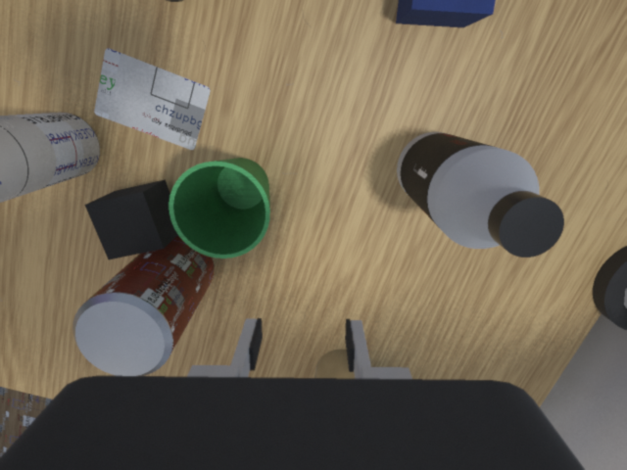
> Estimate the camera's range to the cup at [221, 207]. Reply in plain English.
The distance from the camera to the cup at [221, 207] is 33.4 cm.
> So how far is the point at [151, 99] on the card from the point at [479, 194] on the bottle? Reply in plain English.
The vector from the point at [151, 99] on the card to the point at [479, 194] on the bottle has a length of 26.5 cm.
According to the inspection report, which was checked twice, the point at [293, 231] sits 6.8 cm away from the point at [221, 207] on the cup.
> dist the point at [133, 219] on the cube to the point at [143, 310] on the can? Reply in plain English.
The point at [133, 219] on the cube and the point at [143, 310] on the can are 8.9 cm apart.
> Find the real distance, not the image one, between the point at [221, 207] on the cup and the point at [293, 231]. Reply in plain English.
The segment joining the point at [221, 207] on the cup and the point at [293, 231] has a length of 6.8 cm.
